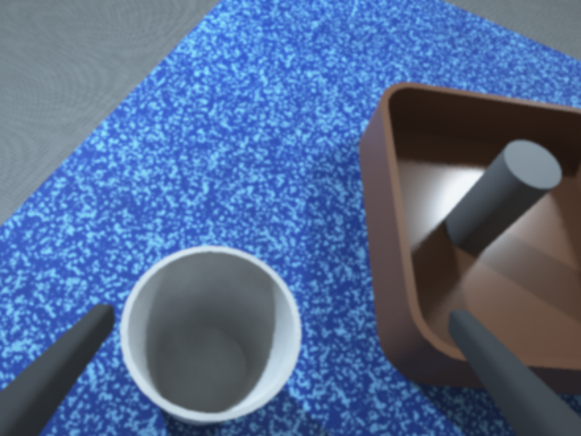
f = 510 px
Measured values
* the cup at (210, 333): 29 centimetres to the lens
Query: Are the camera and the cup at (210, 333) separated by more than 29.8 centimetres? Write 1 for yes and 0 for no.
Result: 0
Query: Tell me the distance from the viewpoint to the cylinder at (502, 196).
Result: 30.9 centimetres
